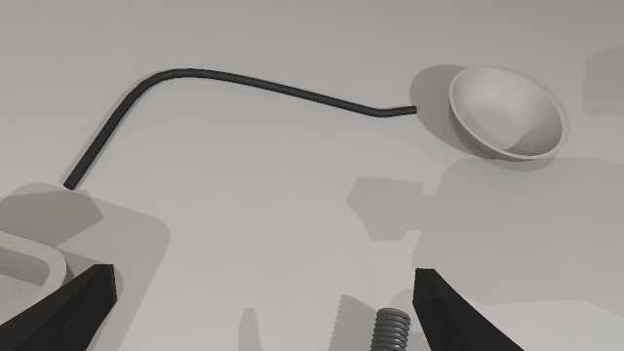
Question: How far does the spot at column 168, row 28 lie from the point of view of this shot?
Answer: 39.8 cm

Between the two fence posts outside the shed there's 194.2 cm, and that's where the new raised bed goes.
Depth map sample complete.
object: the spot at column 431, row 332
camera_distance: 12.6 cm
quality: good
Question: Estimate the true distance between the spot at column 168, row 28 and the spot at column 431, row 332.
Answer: 34.7 cm

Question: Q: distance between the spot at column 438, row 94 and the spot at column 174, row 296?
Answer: 27.2 cm

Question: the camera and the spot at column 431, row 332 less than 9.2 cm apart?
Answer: nope

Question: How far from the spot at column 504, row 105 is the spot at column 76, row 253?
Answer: 34.6 cm

